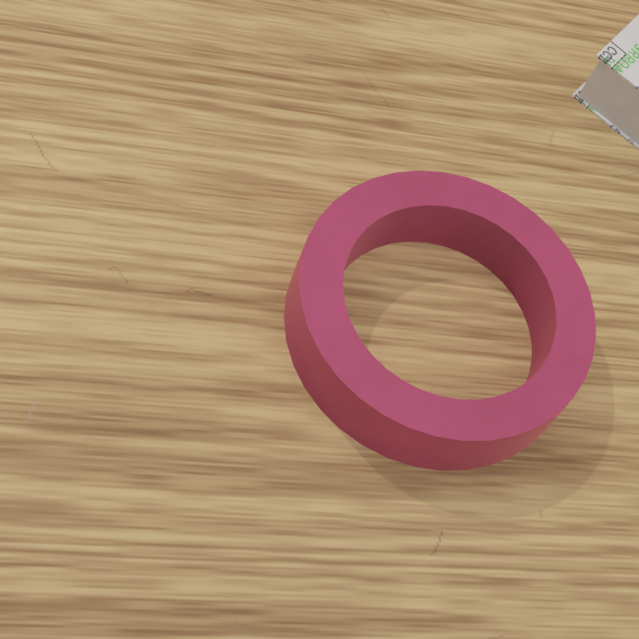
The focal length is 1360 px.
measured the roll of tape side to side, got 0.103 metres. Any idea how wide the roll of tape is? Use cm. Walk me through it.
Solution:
Real size = 10.3 cm, as given
No estimate is needed, so the answer is 10.3 cm.
